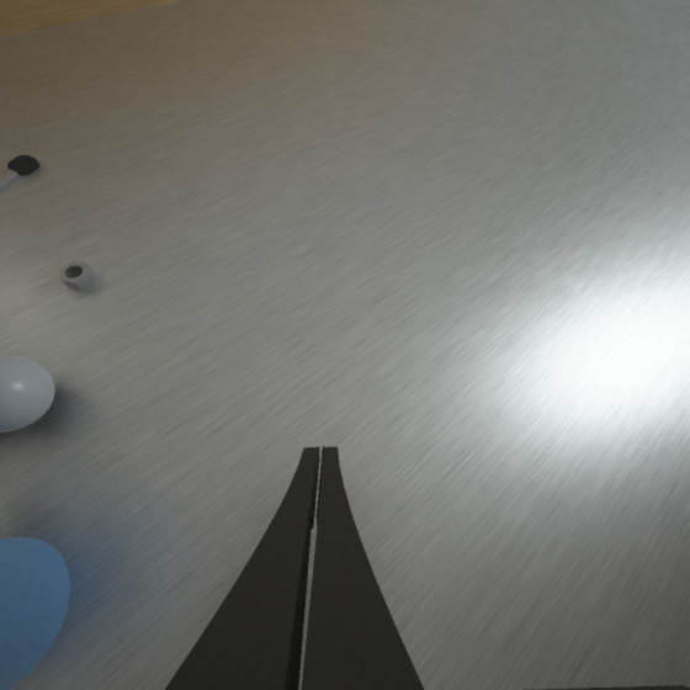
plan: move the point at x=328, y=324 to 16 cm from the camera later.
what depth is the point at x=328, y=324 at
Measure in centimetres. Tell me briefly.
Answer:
Around 28 cm.
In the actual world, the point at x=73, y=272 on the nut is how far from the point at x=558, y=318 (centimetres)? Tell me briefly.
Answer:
Close to 41 cm.
